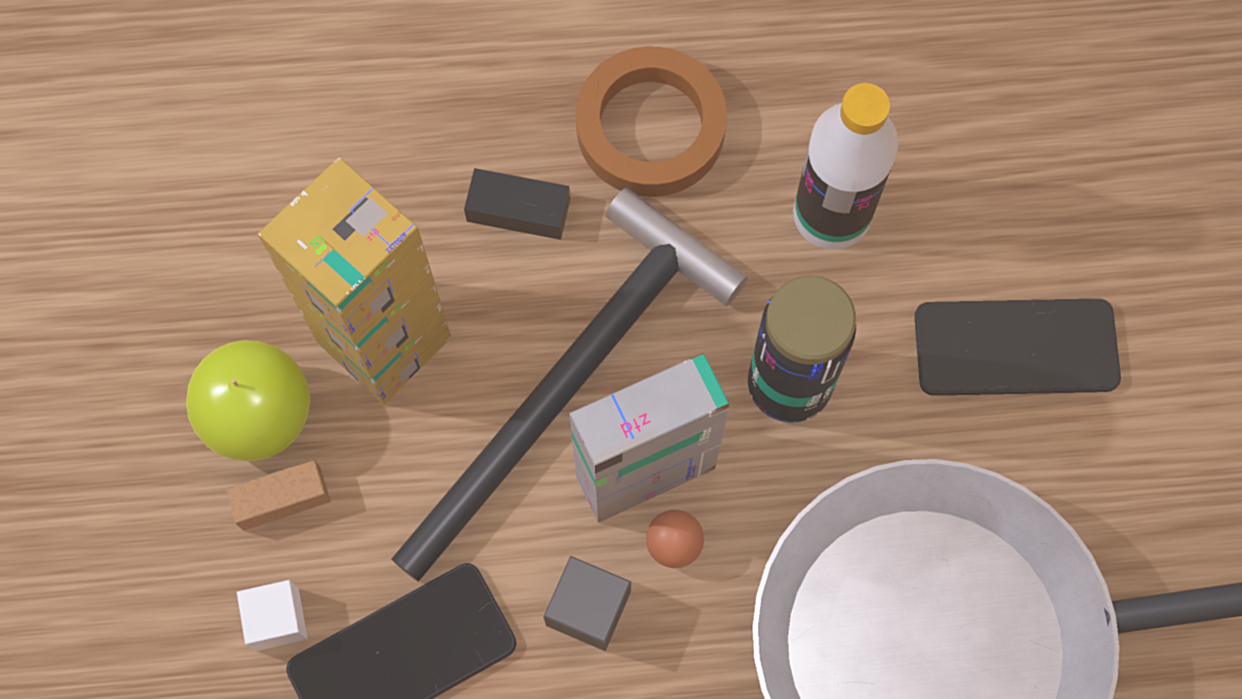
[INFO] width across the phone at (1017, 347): 7 cm
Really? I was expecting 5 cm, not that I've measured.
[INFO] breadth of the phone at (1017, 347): 7 cm
